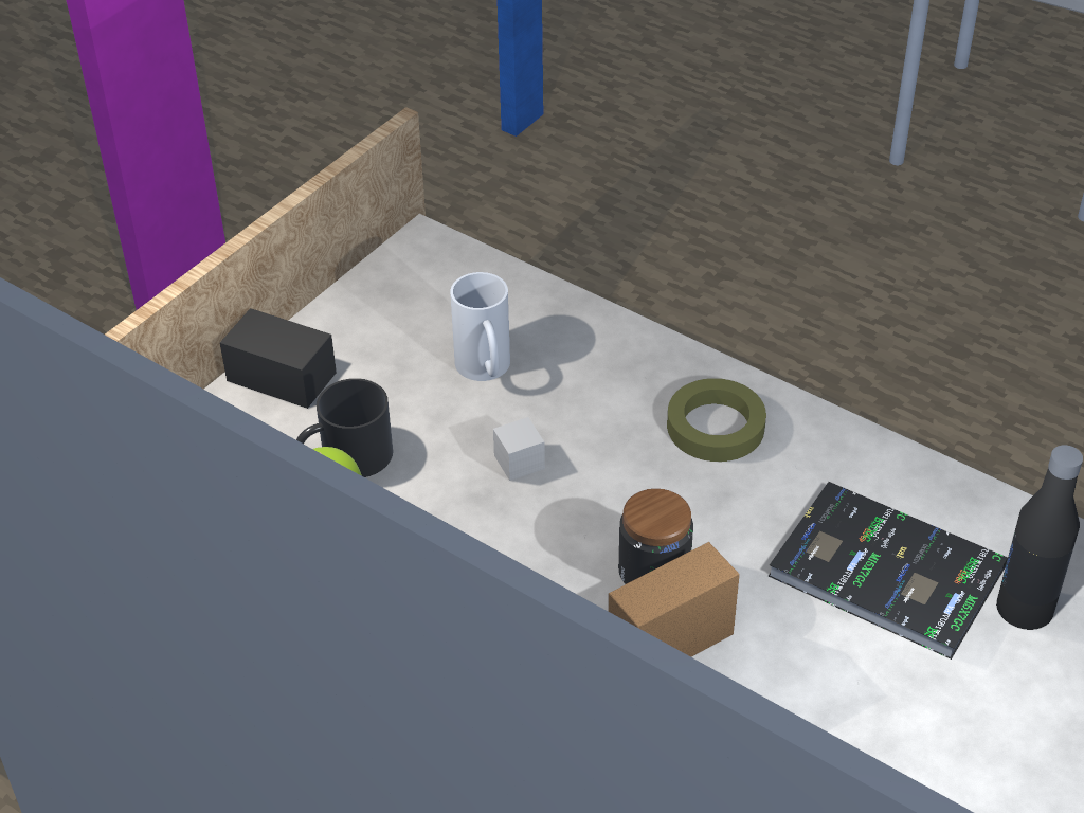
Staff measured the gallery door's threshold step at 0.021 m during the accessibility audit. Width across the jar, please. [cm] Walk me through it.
Depth ≈ 187.4 cm
Edge pixels: (619, 536), (692, 536)
Size in pixels = 692 - 619 = 73 px
Focal length ≈ 1790 px
Actual size = depth · size in pixels / focal length = 187.4 · 73 / 1790 = 7.6 cm
